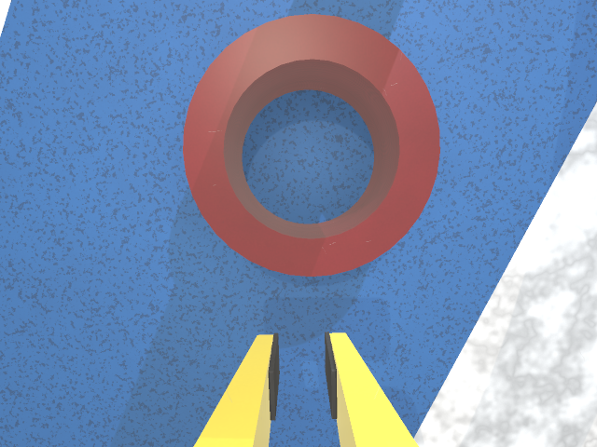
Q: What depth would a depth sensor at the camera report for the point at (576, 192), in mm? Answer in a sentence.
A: The camera is 194 millimetres from the point at (576, 192).
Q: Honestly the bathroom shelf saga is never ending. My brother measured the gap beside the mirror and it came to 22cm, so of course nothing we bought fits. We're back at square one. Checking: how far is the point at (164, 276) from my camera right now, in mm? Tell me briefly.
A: 199 millimetres.
